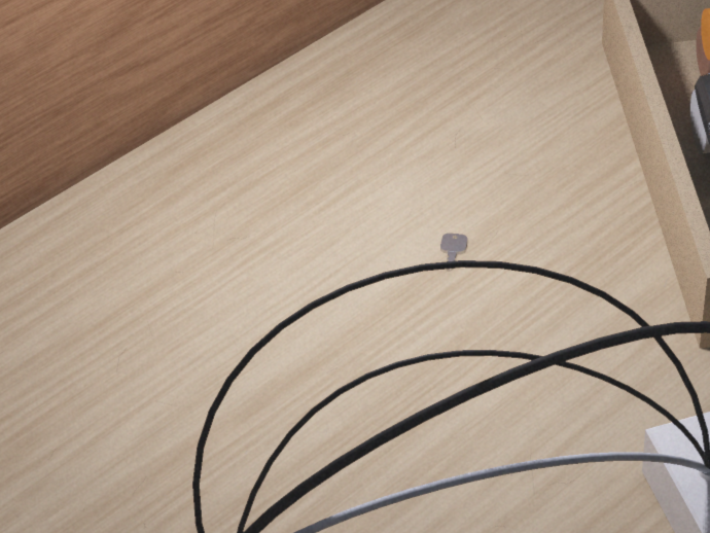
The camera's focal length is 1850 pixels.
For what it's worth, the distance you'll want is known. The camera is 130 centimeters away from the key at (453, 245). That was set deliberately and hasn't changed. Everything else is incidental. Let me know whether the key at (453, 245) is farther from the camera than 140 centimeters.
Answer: no
